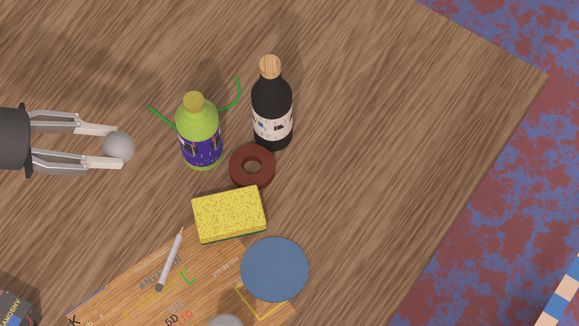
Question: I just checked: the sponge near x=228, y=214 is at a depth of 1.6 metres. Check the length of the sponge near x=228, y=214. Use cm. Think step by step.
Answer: Distance from the camera = 160.0 cm (your figure)
Opposite edges: (195, 222), (262, 207)
Apparent span = sqrt((262 - 195)^2 + (222 - 207)^2) = 69 px
Focal length: about 1250 px
Actual span = distance from the camera * apparent span / focal length = 160.0 * 69 / 1250 = 8.8 cm
